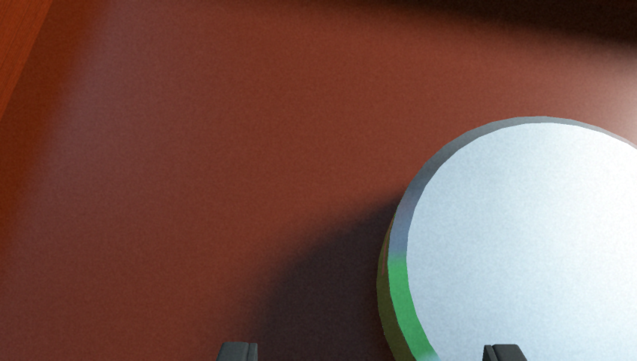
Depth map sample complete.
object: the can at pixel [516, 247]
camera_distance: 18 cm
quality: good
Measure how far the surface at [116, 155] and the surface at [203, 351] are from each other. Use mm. From the surface at [116, 155] to the surface at [203, 351] it is 82 mm.
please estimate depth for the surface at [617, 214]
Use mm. Measured from the camera, the surface at [617, 214] is 184 mm away.
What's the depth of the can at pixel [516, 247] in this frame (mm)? Measured from the camera, the can at pixel [516, 247] is 180 mm away.
